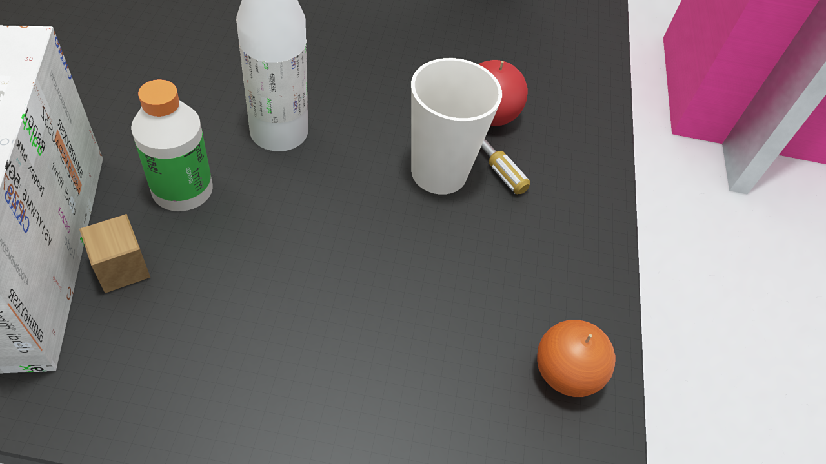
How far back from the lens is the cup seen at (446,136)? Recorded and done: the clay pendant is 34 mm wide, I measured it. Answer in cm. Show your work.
Actual span ~ 7.1 cm
Edges: (411, 126), (489, 126)
Span in the image = 489 - 411 = 78 px
Focal length ~ 680 px
Depth = focal length * actual span / span in the image = 680 * 7.1 / 78 = 61.9 cm
